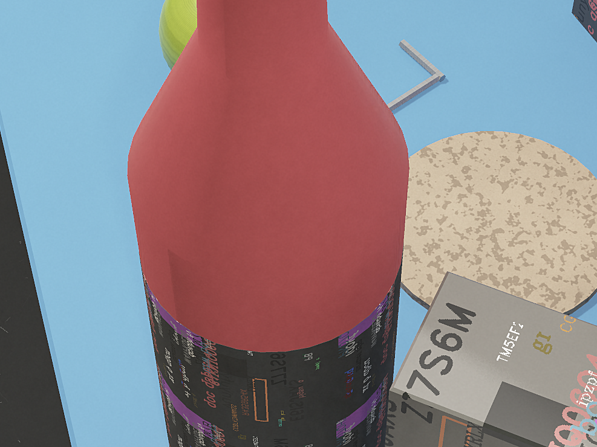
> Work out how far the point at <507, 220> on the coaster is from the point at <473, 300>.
24 cm.
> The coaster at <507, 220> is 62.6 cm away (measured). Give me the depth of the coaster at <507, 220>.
62.6 cm.
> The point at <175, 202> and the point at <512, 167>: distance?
26.9 cm.
